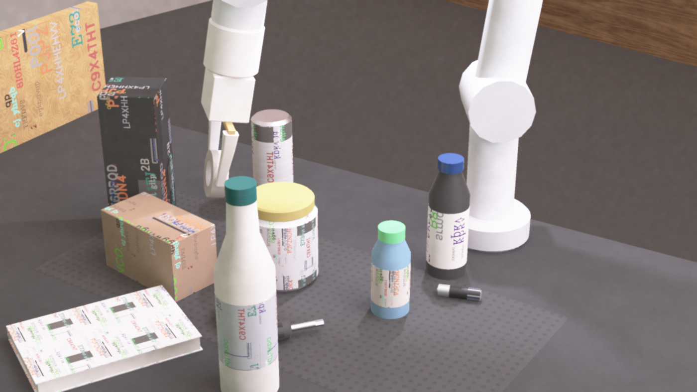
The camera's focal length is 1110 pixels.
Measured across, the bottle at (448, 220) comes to 5 cm.
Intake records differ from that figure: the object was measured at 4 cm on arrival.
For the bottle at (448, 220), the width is 4 cm.
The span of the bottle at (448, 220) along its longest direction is 13 cm.
